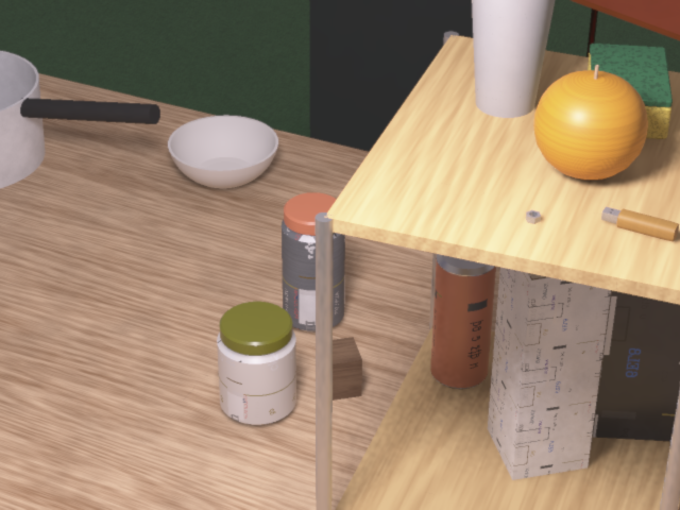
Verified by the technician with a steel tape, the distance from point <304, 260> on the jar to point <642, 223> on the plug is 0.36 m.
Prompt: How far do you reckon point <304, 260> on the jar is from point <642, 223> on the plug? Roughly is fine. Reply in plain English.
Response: It comes to 0.36 m.

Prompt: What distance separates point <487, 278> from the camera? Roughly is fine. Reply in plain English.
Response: That's 1.06 m.

